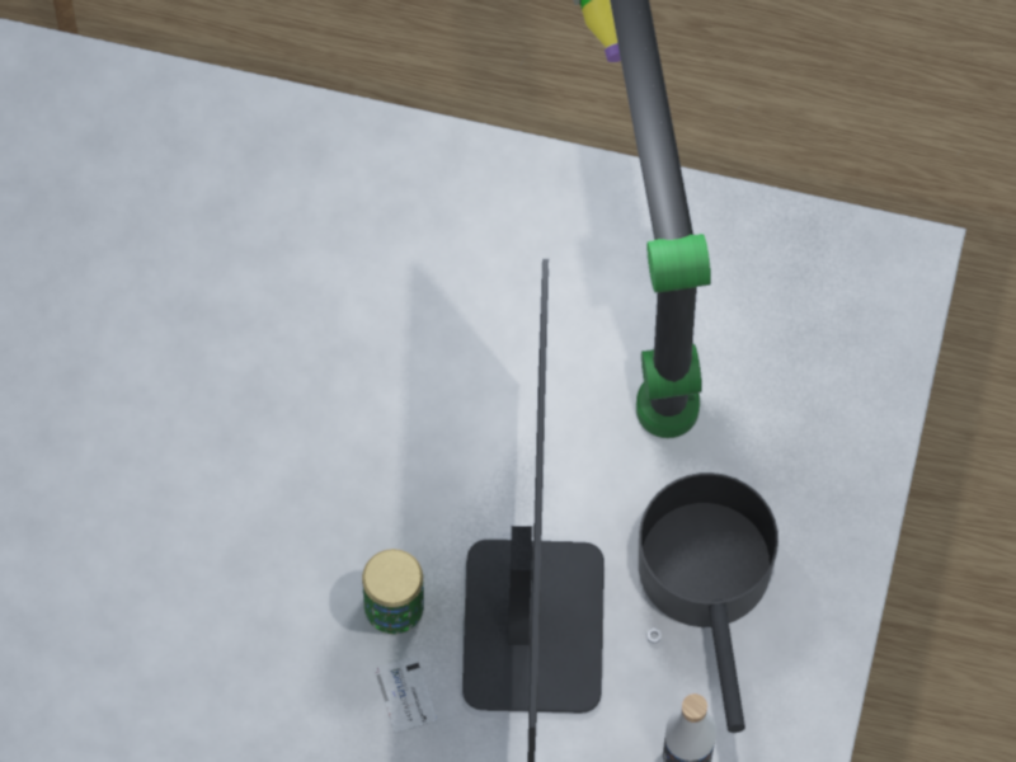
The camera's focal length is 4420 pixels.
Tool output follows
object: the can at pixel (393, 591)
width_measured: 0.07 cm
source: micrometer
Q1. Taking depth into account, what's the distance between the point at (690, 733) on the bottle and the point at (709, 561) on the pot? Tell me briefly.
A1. Just about 0.33 m.

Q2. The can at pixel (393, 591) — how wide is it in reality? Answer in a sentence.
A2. 0.07 cm can't be right. It looks like about 0.07 m.

